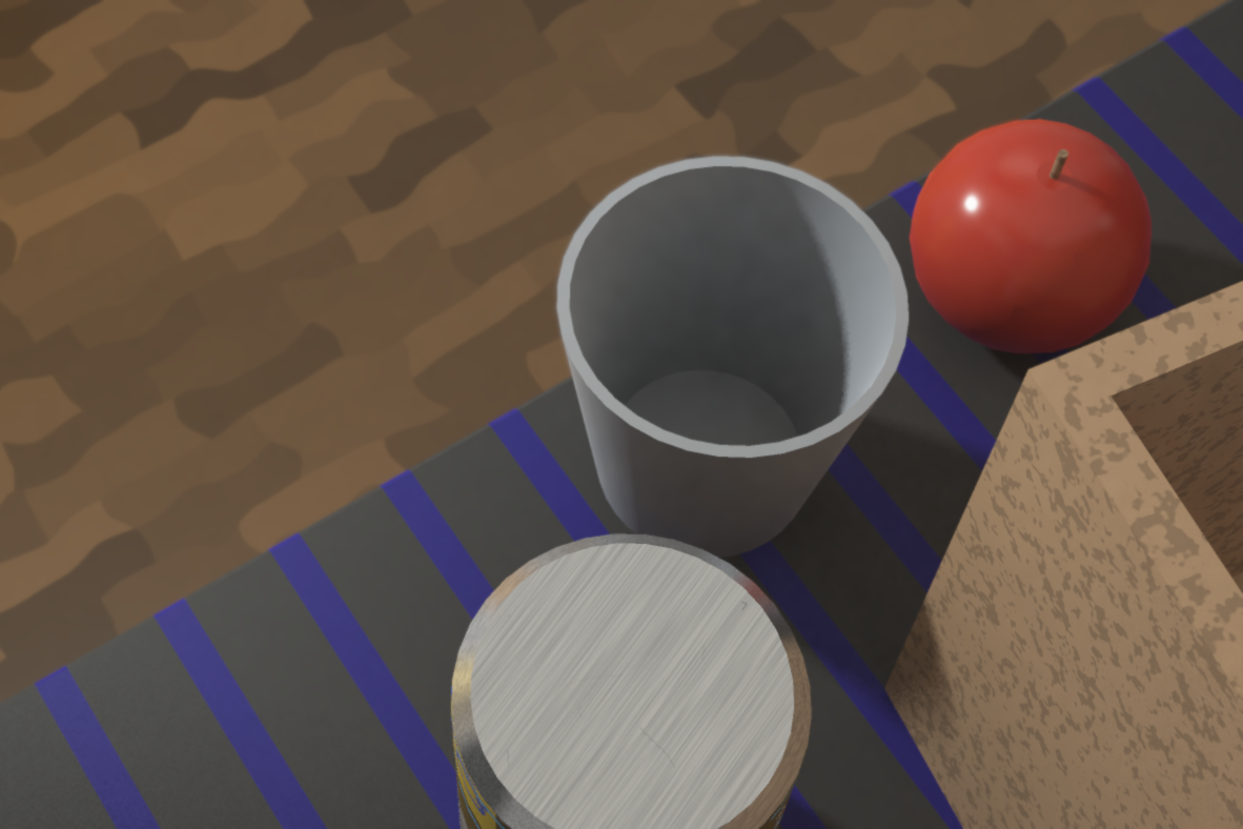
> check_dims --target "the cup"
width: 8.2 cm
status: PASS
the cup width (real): 8.2 cm
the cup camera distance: 56.5 cm
